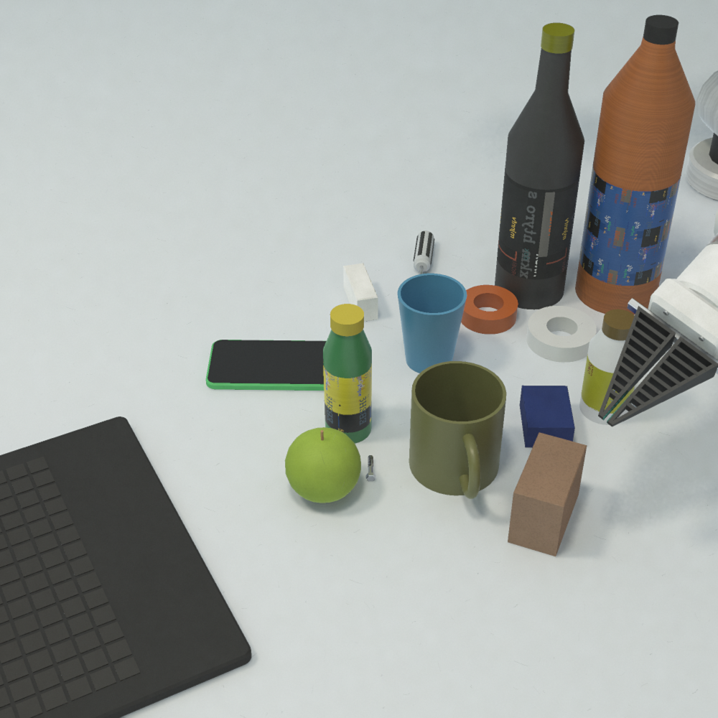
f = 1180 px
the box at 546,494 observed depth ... 38.4 inches
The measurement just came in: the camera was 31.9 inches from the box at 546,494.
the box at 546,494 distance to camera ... 31.9 inches
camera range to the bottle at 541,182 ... 38.2 inches
